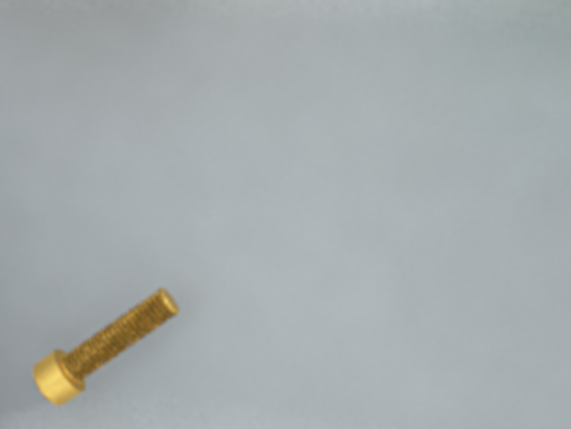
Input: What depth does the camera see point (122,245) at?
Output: Estimated at 17 centimeters.
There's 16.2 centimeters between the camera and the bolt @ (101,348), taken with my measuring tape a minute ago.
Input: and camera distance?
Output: I'll go with the given 16.2 centimeters.
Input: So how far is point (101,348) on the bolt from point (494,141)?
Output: It comes to 7.8 centimeters.
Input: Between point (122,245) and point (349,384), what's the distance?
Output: It comes to 4.9 centimeters.
